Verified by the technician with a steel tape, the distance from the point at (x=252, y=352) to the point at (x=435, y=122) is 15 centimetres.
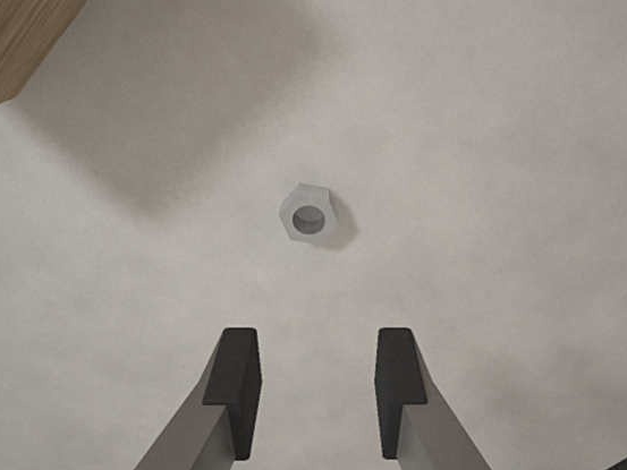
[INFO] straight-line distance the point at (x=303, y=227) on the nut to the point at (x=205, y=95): 8 centimetres.
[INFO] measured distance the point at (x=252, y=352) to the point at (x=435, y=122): 15 centimetres.
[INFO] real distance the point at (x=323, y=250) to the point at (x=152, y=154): 10 centimetres.
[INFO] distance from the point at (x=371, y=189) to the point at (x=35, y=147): 16 centimetres.
